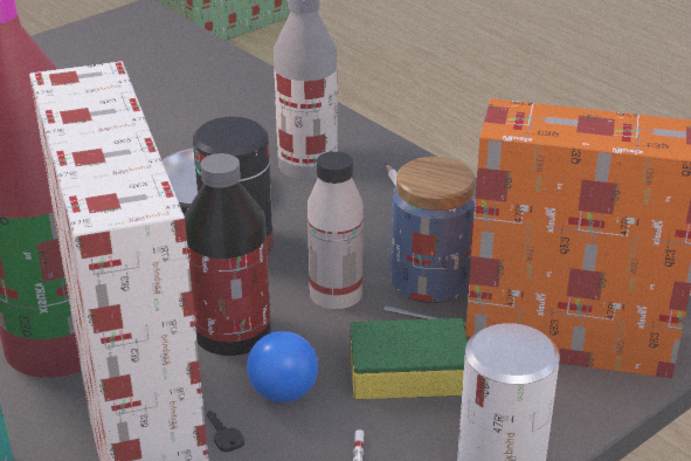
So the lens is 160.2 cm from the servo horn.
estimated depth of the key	98.6 cm
